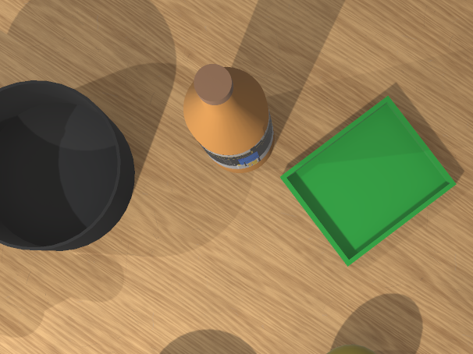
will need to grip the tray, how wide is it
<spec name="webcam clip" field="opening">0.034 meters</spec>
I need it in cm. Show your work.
Distance: about 106.8 cm
Edges: (314, 221), (421, 139)
Apparent size = sqrt((421 - 314)^2 + (221 - 139)^2) = 135 px
Focal length: about 990 px
Physical size = distance * apparent size / focal length = 106.8 * 135 / 990 = 14.6 cm
